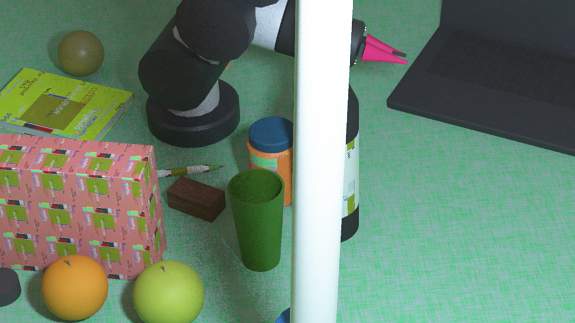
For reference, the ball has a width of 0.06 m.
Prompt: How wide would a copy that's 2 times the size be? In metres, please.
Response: 0.12

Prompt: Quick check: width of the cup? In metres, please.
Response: 0.05

